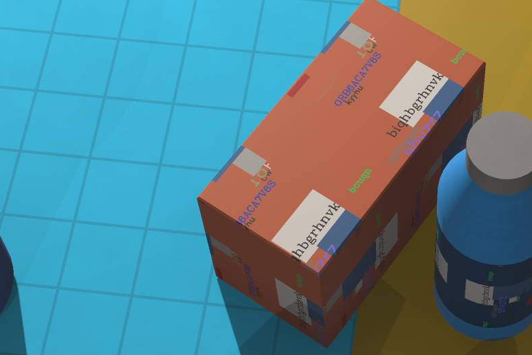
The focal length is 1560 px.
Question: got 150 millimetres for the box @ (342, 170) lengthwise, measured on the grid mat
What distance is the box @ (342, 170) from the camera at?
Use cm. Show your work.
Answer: Real size = 15.0 cm (given)
Edge pixels: (245, 295), (440, 37)
Size in the image = √((440 − 245)² + (295 − 37)²) = 323 px
Depth = focal length × real size ÷ size in the image = 1560 × 15.0 ÷ 323 = 72.4 cm
